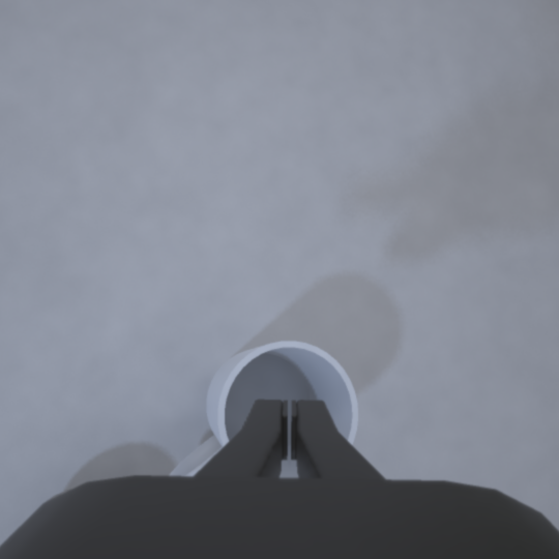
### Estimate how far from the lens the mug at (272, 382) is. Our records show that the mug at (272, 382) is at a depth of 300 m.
About 300 millimetres, going by the photo. Is 300 m a typo?

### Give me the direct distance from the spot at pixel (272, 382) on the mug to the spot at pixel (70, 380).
Roughly 119 millimetres.

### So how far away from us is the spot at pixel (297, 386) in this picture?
The depth is 303 millimetres.

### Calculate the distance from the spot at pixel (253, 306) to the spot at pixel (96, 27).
About 216 millimetres, straight-line.

